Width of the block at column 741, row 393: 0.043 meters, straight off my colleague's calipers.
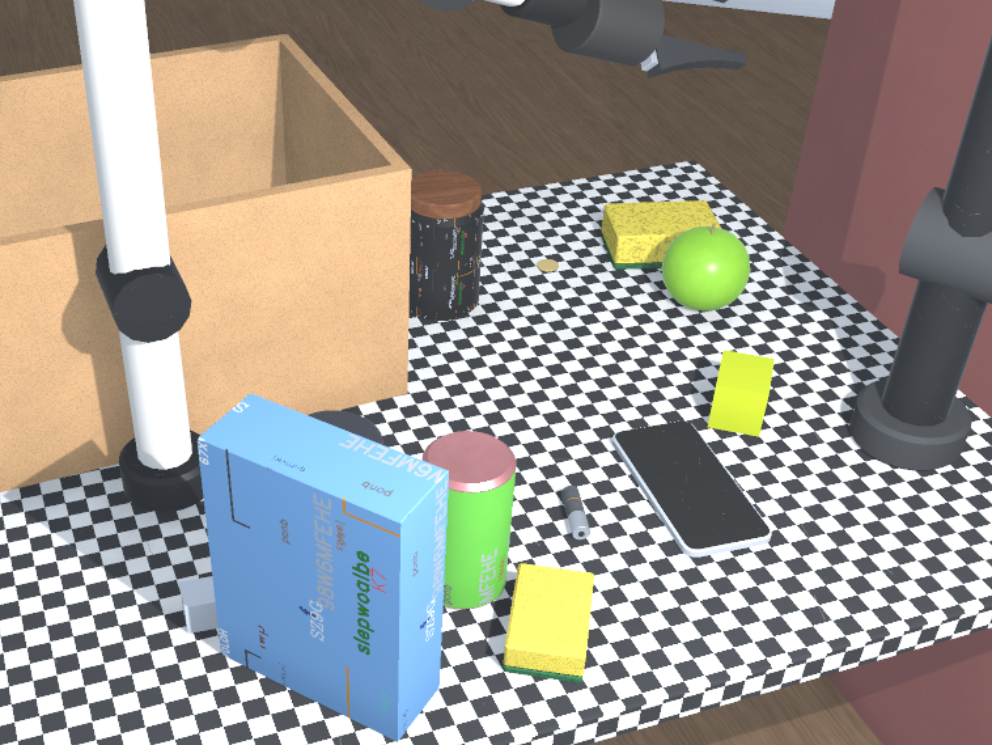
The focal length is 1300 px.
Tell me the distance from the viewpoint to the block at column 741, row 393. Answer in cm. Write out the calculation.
True size ≈ 4.3 cm, as given
Edge pixels: (716, 388), (768, 398)
Apparent size = √((768 - 716)² + (398 - 388)²) = 53 px
Distance = focal length × true size / apparent size = 1300 × 4.3 / 53 = 105.5 cm
